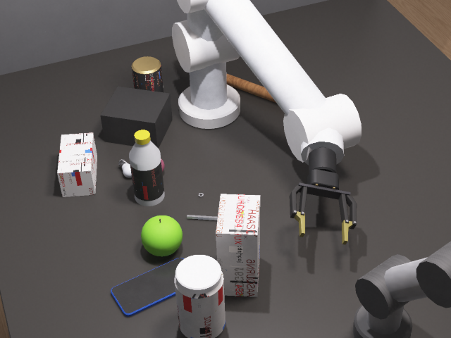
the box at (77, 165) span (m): 0.14
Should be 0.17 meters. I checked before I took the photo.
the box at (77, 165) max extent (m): 0.17
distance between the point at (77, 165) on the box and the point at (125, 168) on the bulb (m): 0.13
